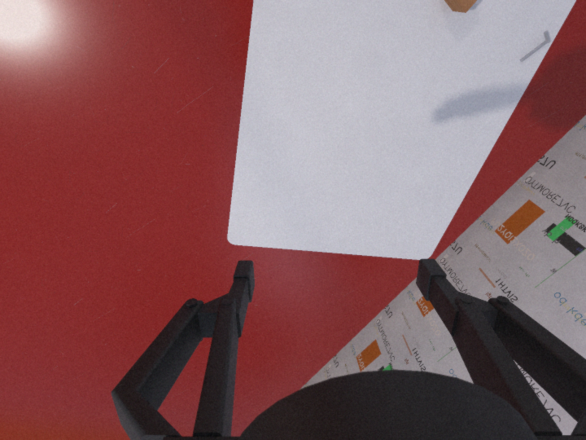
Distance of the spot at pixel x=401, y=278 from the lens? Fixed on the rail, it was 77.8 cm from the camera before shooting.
77.8 cm.
